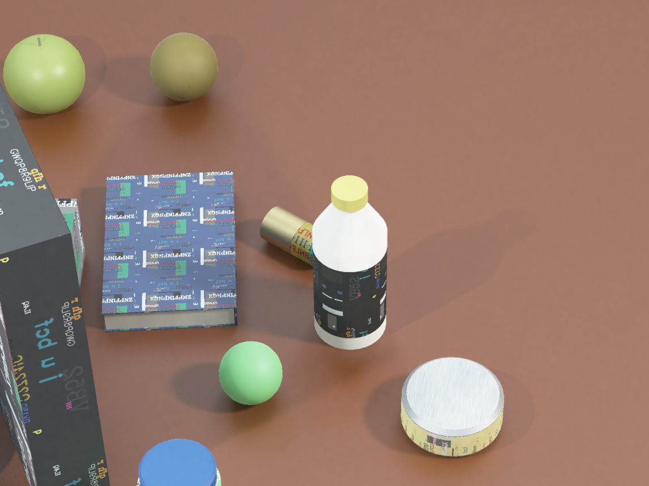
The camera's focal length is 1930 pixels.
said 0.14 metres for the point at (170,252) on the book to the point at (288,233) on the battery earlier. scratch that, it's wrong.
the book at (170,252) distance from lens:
1.73 metres
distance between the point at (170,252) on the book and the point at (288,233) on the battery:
0.11 metres
